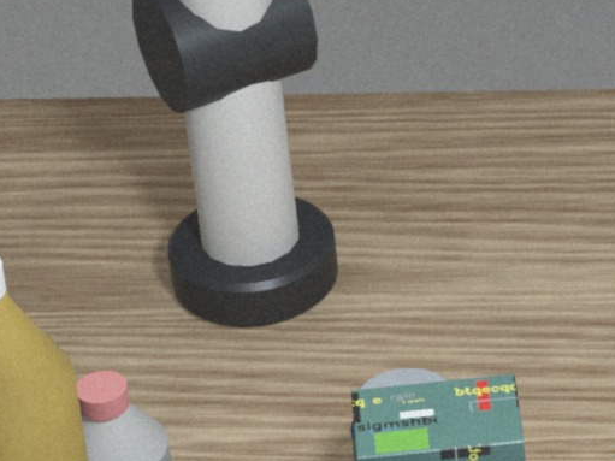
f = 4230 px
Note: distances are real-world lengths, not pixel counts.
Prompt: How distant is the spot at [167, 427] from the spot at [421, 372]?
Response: around 21 cm

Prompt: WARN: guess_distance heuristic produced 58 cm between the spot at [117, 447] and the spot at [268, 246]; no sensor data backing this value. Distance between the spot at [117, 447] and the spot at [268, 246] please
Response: around 30 cm

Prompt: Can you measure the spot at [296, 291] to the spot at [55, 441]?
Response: around 44 cm

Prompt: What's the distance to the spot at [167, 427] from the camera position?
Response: around 262 cm

